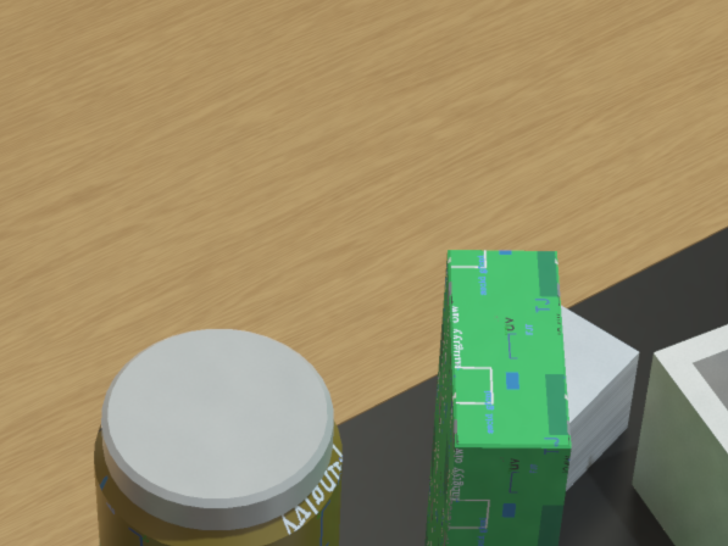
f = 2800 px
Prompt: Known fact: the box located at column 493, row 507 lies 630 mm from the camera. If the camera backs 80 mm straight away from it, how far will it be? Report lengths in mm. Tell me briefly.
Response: It works out to 710 mm.

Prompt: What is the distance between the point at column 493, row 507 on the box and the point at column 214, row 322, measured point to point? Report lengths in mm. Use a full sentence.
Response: The point at column 493, row 507 on the box and the point at column 214, row 322 are 922 mm apart.

